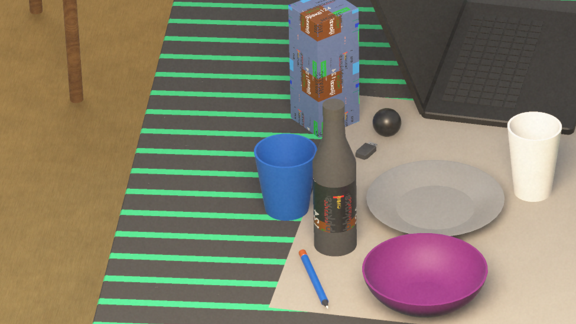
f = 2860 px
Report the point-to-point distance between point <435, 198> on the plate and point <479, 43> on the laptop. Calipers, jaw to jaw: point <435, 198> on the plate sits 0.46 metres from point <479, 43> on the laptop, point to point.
0.46 metres
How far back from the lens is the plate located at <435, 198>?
4.47 metres
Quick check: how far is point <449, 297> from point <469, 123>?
0.49 metres
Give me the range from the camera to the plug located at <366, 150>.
4.58 metres
